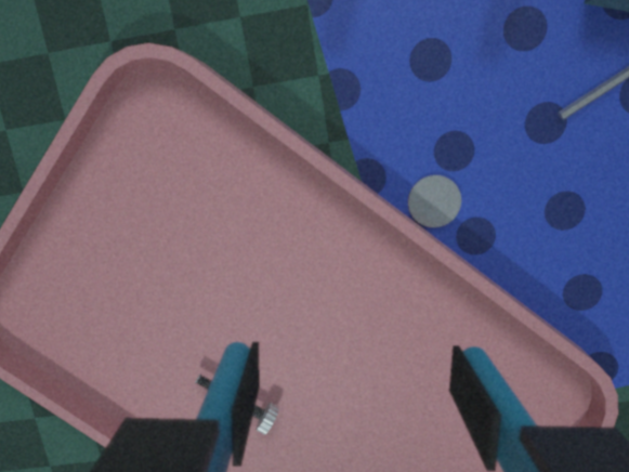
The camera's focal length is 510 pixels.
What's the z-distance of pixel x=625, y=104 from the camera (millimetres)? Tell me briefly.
Somewhere near 212 mm.

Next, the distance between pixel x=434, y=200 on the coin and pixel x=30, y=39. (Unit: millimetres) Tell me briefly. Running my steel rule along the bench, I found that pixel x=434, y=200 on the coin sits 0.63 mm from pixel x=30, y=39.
About 191 mm, going by the photo. Is 0.63 mm a typo?

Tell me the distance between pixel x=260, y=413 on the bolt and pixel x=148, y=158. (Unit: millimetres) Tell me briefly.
That's roughly 130 mm.

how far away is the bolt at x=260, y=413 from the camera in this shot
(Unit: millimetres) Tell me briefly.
Around 243 mm.

